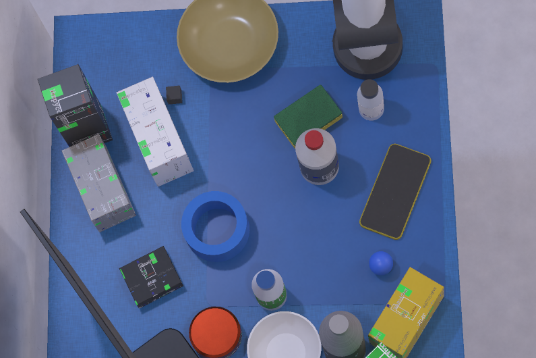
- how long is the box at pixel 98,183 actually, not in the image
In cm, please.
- ~15 cm
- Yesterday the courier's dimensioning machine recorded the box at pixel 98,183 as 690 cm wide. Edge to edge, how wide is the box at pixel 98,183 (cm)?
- I think there's been a mix-up: it looks like 7 cm, not 690 cm.
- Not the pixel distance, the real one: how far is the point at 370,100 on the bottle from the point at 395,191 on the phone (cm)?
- ~16 cm
